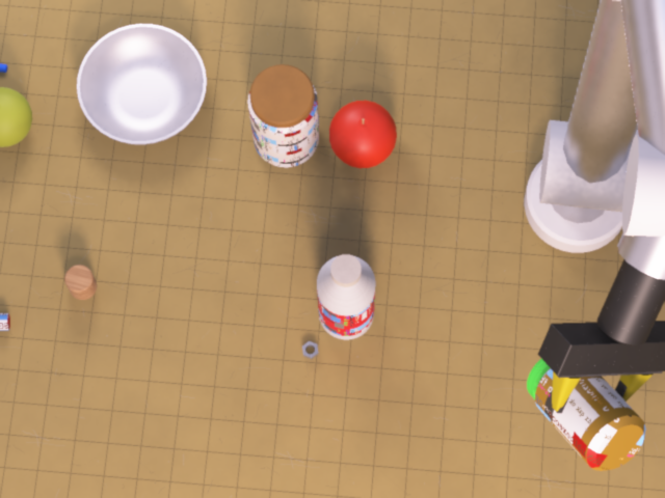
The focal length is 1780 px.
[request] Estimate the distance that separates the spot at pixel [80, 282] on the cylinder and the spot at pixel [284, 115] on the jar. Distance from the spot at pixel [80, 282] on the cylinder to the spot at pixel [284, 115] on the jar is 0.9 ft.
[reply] 0.9 ft
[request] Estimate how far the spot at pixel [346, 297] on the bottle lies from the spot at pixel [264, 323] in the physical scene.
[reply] 0.5 ft
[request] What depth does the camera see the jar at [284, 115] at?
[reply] 5.8 ft
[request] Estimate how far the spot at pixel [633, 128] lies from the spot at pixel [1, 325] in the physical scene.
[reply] 2.2 ft
